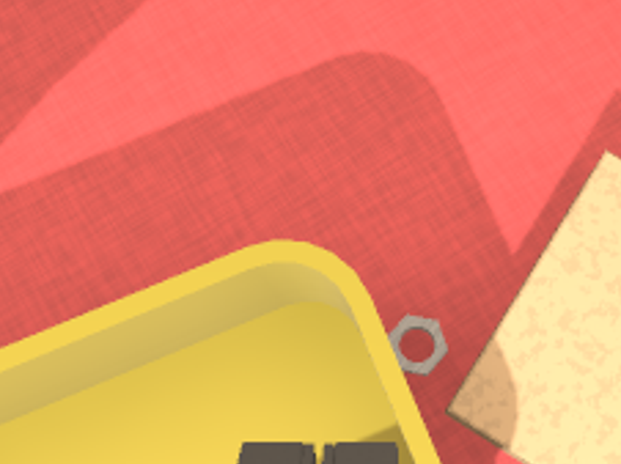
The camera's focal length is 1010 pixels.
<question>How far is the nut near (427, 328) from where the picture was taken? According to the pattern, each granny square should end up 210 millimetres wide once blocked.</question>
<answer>about 294 millimetres</answer>
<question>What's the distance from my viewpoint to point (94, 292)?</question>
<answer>about 314 millimetres</answer>
